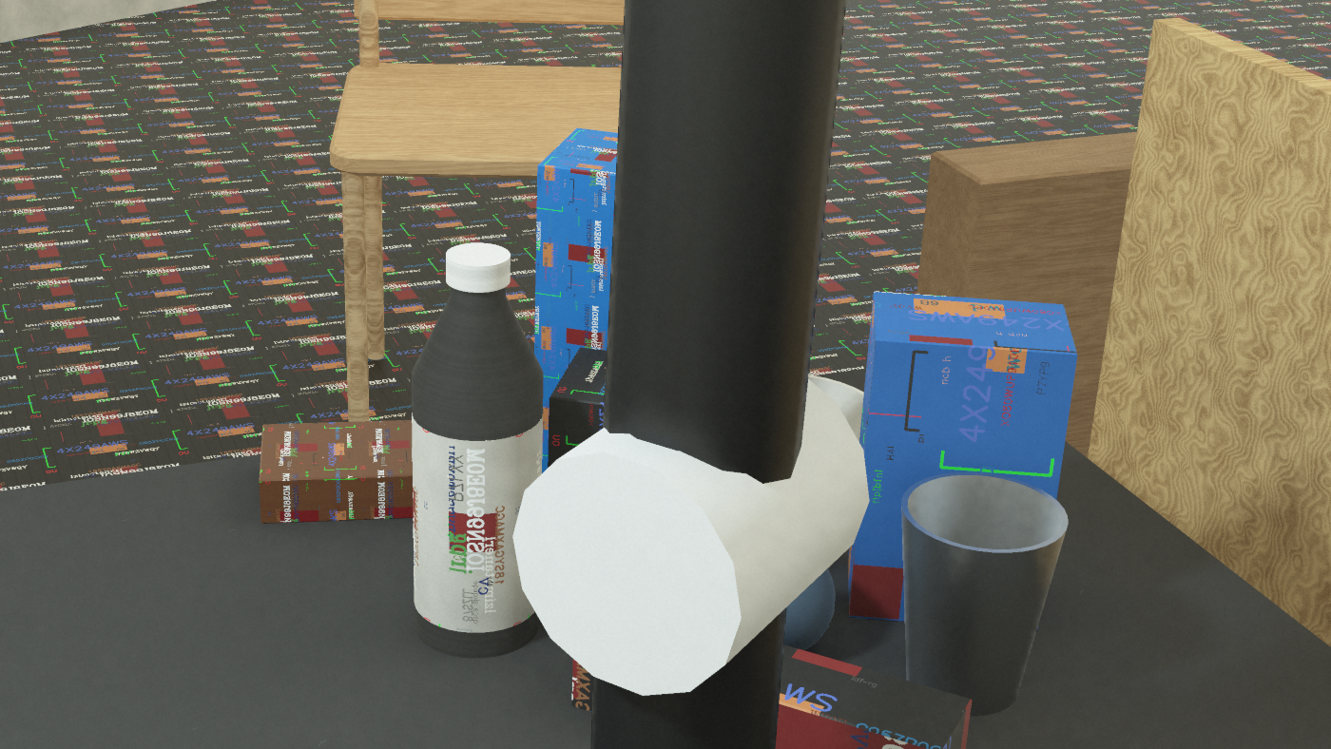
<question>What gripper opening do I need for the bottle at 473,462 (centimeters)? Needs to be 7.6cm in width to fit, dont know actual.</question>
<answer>approximately 6.1cm</answer>
